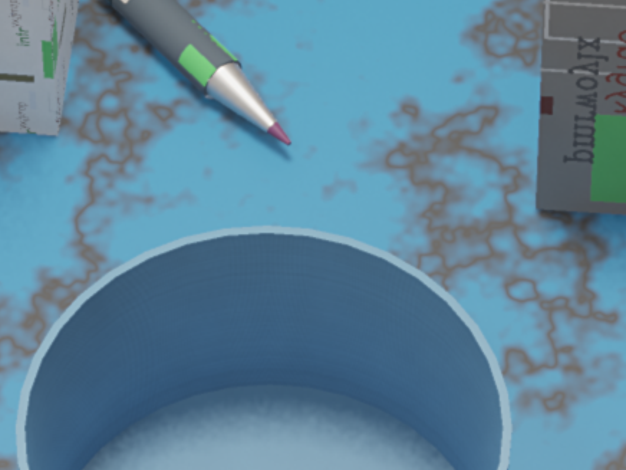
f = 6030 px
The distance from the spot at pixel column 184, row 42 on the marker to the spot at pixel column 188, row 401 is 0.15 m.
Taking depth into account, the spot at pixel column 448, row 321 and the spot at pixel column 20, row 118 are 0.23 m apart.
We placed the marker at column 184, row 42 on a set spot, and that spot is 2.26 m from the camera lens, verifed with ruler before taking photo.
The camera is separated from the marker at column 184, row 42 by 2.26 m.
